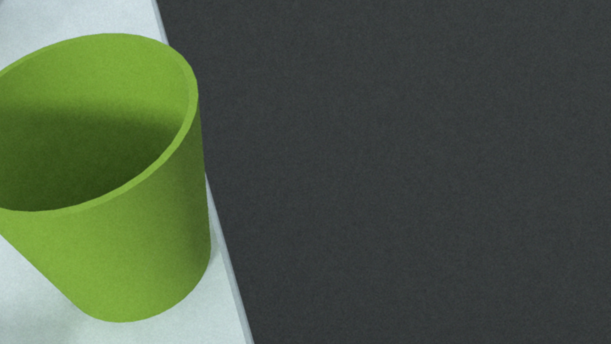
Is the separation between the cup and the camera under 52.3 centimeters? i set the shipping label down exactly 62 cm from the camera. Yes.
